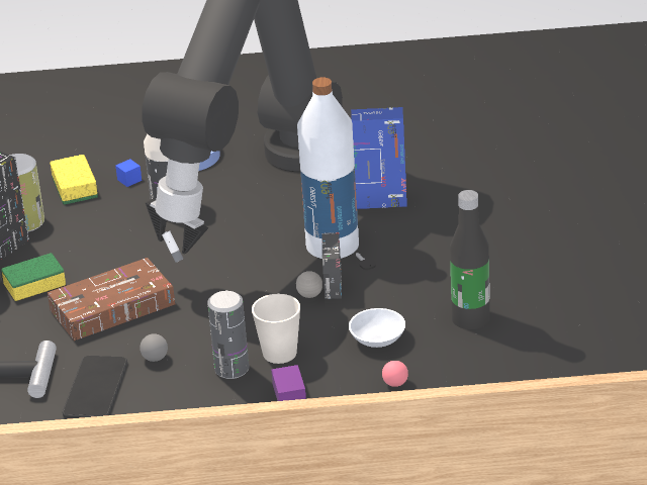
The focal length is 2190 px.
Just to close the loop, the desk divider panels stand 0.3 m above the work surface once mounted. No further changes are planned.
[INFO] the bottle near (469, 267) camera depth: 3.3 m.
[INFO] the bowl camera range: 3.4 m.
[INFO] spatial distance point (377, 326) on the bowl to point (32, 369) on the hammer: 0.5 m.
